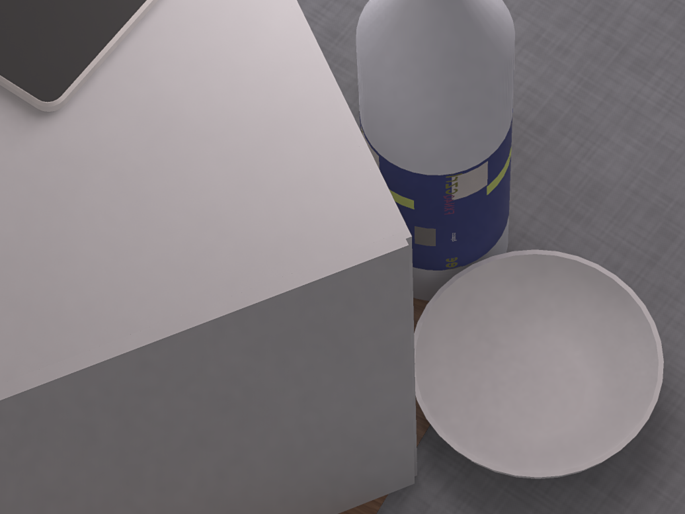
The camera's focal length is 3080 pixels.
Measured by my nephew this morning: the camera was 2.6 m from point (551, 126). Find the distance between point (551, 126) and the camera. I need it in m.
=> 2.6 m
